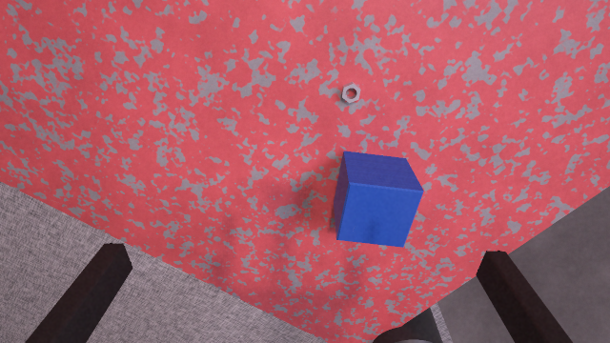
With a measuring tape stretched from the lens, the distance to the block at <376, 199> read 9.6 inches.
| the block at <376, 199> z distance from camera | 9.6 inches |
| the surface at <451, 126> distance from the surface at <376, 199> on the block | 4 inches |
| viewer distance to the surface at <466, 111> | 10.5 inches |
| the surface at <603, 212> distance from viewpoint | 22.2 inches |
